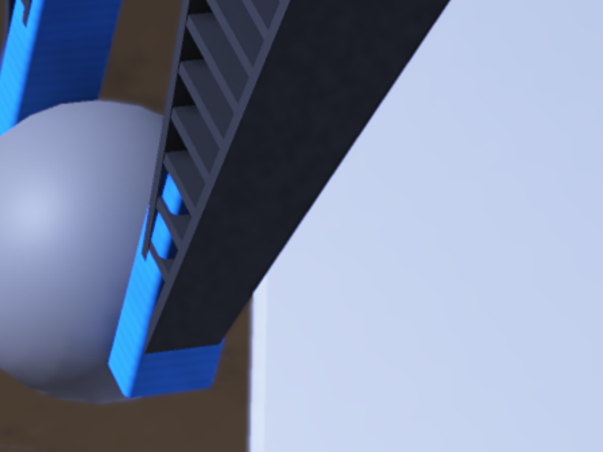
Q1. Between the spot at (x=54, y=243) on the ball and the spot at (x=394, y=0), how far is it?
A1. 81 millimetres

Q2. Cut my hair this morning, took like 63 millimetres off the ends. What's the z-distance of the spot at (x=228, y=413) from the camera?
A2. 1833 millimetres

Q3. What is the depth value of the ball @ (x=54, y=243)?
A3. 579 millimetres

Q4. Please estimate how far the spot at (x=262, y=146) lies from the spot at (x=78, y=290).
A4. 52 millimetres

